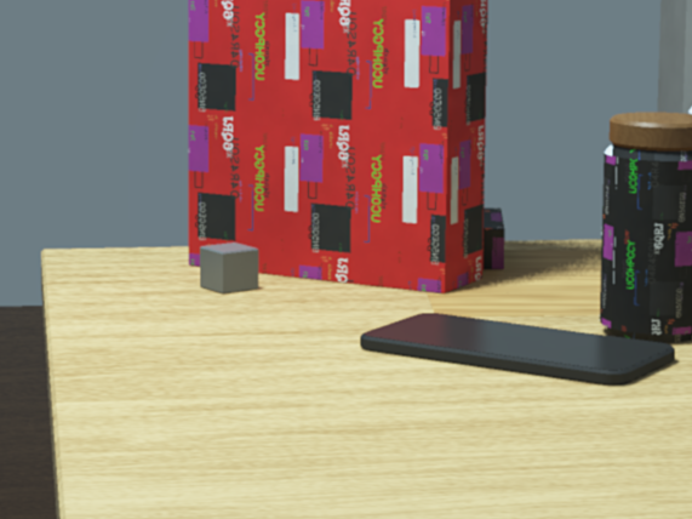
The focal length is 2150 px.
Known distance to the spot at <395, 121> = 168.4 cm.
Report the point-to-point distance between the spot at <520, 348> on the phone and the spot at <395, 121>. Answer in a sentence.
As the crow flies, the spot at <520, 348> on the phone to the spot at <395, 121> is 29.5 cm.
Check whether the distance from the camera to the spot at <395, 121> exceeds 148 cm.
Yes.
